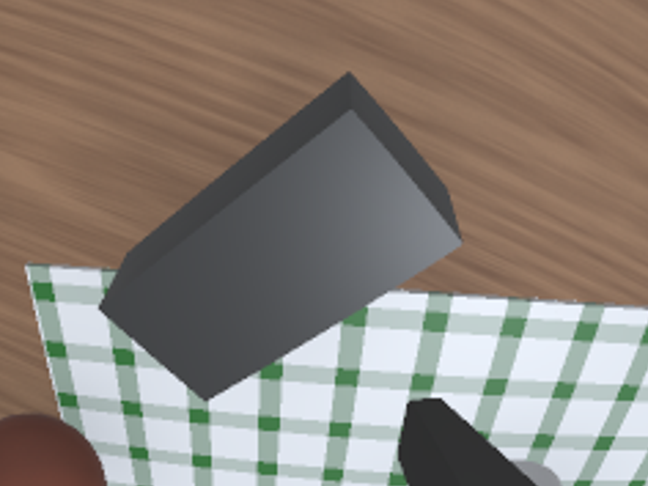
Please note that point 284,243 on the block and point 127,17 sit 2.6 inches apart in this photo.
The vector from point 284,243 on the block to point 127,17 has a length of 2.6 inches.
